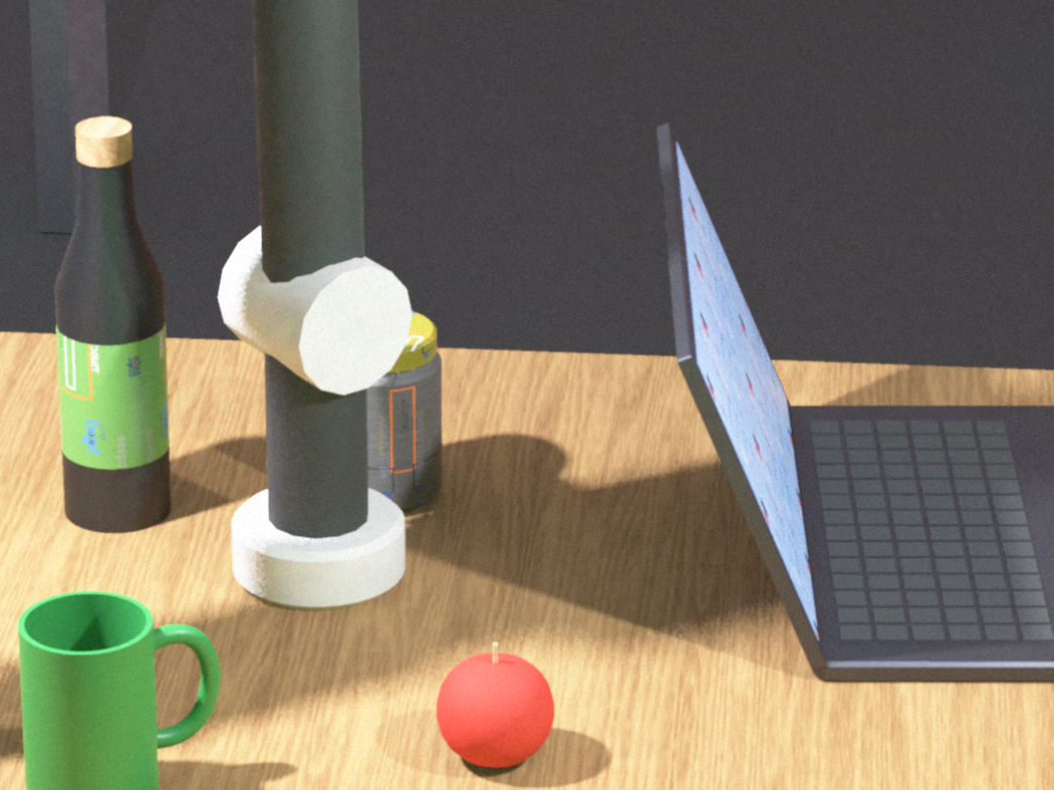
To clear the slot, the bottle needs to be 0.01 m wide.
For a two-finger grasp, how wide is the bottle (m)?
0.06 m
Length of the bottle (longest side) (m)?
0.24 m
